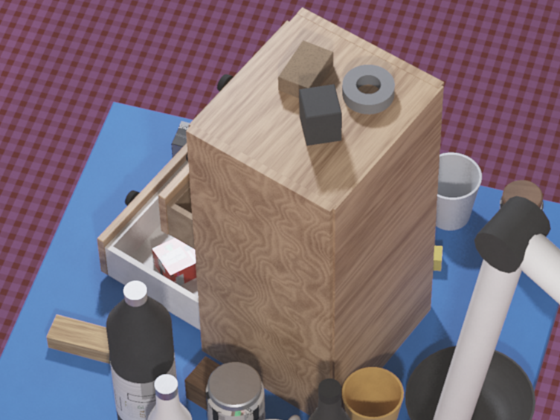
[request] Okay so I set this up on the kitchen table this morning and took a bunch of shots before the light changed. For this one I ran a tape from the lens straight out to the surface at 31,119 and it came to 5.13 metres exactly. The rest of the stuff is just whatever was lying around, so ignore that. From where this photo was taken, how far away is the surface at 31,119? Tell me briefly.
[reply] That's 5.13 metres.
